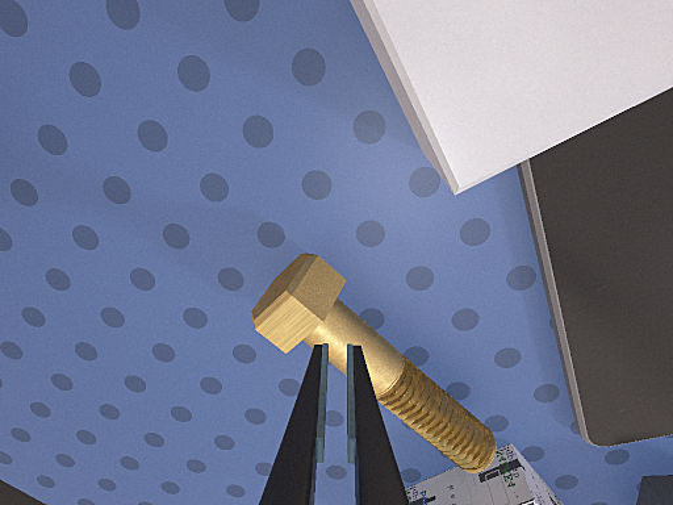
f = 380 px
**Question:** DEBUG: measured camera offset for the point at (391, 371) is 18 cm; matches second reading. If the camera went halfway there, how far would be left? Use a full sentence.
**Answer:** It works out to 9 cm.

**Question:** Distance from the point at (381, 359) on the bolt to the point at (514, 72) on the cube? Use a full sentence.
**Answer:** Between the point at (514, 72) on the cube and the point at (381, 359) on the bolt, the distance is 13.1 cm.

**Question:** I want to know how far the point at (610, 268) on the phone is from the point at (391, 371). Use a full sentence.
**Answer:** A string stretched from the point at (610, 268) on the phone to the point at (391, 371) would measure 11 cm.

